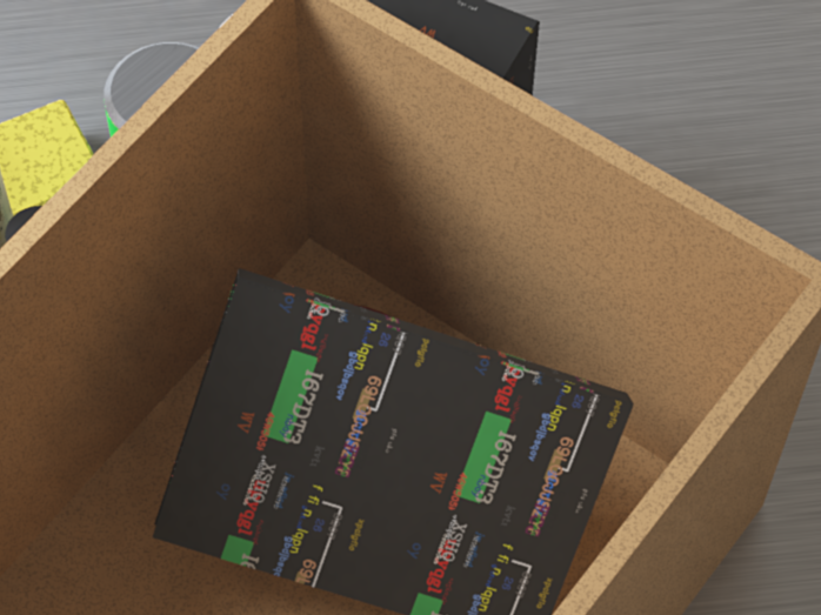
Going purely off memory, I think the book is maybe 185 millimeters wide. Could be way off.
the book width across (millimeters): 138
